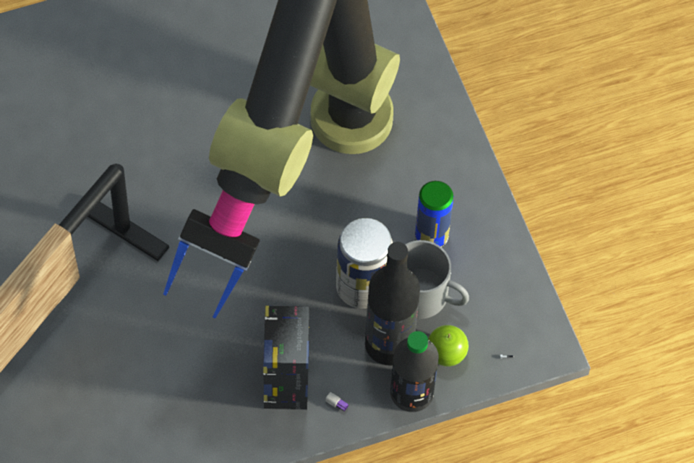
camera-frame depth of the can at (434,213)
About 370 cm.
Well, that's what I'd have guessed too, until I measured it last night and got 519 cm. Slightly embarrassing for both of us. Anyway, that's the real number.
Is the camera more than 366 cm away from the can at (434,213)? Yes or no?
Yes.
